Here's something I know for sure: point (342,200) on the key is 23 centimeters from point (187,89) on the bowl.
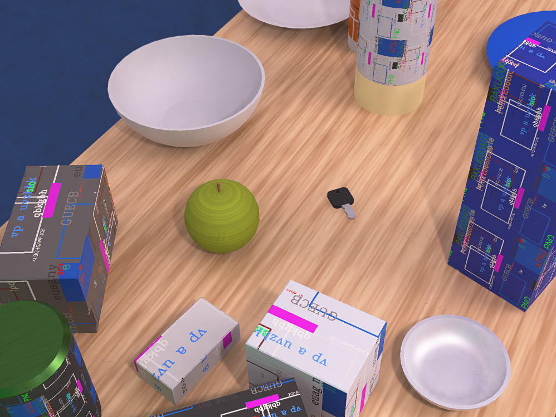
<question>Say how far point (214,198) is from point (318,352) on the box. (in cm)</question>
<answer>Approx. 18 centimeters</answer>
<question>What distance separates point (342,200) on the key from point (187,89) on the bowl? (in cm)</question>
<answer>23 centimeters</answer>
